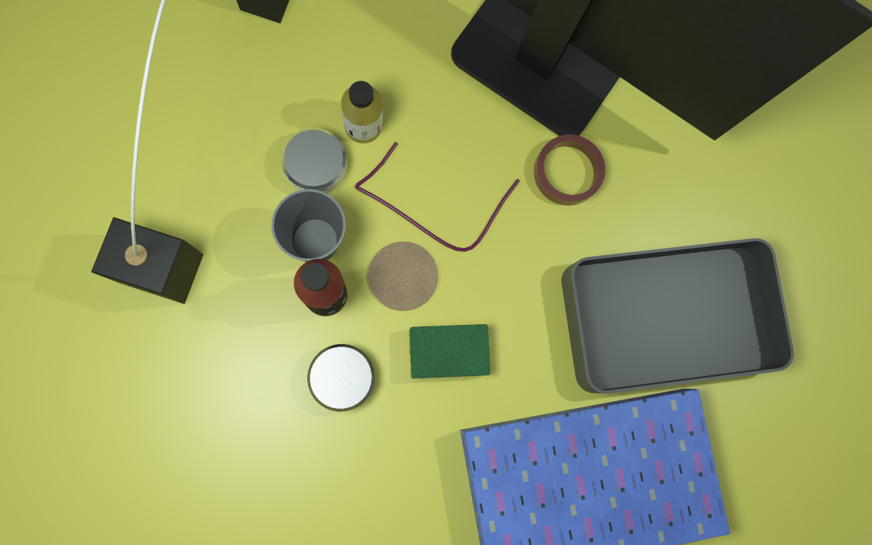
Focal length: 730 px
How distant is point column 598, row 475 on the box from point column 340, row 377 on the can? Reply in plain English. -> The distance is about 0.344 meters.
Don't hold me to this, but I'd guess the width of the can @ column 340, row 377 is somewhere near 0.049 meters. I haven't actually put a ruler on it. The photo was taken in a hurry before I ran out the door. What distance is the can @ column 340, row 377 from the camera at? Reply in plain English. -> Roughly 0.922 meters from the viewpoint.
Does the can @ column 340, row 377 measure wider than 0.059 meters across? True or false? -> True.
